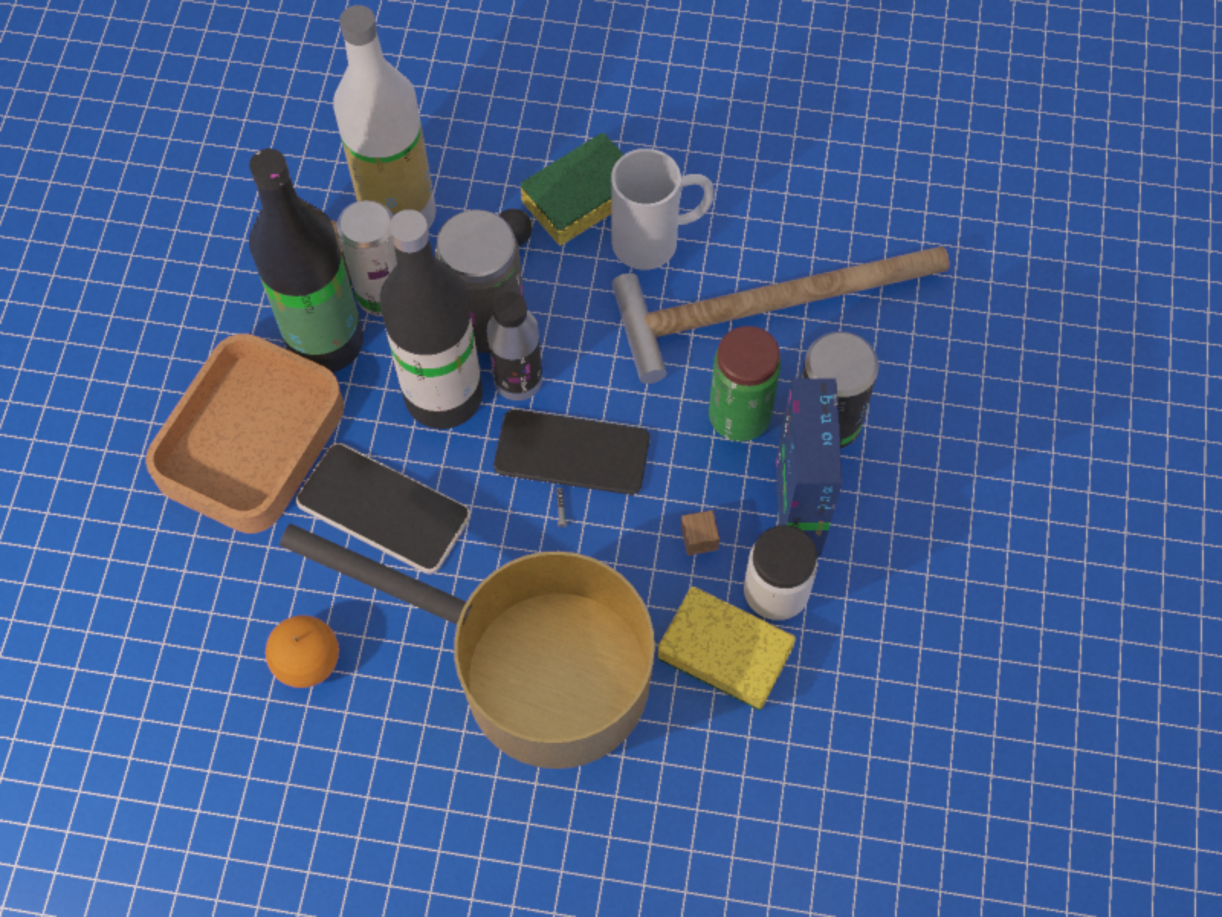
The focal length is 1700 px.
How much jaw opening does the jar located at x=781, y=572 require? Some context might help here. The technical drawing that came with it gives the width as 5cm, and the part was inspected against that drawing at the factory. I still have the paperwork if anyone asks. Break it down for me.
True size = 5.0 cm (given)
No estimate is needed, so the answer is 5.0 cm.
